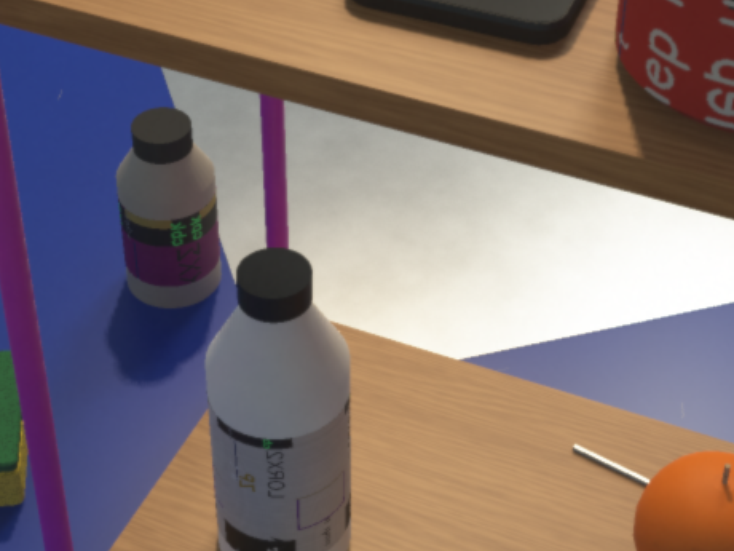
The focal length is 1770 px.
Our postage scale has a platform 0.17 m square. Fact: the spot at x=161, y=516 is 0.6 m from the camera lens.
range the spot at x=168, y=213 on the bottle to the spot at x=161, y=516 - 0.12 m
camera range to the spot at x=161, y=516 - 0.6 m
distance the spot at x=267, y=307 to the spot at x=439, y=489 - 0.13 m
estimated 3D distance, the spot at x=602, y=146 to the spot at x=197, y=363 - 0.32 m
